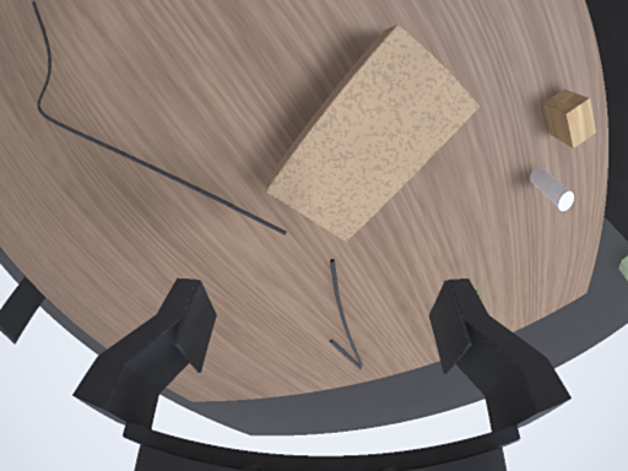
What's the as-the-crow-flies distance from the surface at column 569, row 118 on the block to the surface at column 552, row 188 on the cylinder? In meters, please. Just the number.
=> 0.077
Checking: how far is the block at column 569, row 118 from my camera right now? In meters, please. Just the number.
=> 0.166
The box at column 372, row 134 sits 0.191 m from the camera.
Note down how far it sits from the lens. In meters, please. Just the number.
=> 0.191
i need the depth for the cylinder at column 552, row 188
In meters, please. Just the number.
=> 0.211
